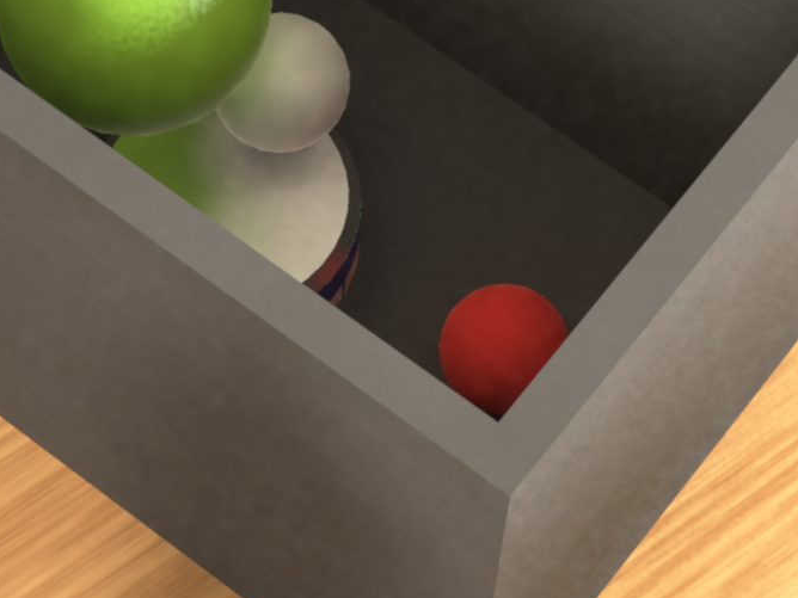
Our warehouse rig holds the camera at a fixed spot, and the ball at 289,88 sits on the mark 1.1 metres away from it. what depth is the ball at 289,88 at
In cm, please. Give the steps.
Distance from the camera ≈ 110.0 cm (from the question)
There's nothing to calculate: the depth is 110.0 cm.
